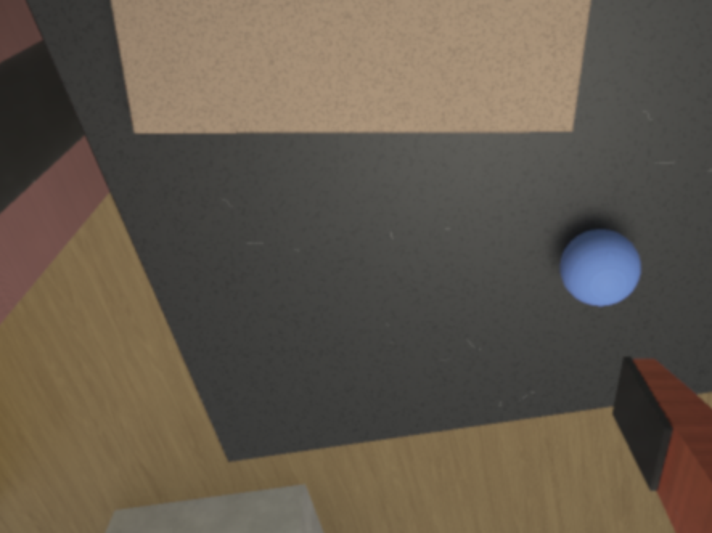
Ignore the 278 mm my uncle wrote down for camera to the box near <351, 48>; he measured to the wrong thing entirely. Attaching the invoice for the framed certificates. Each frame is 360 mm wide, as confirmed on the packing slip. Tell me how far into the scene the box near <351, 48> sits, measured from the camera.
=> 357 mm
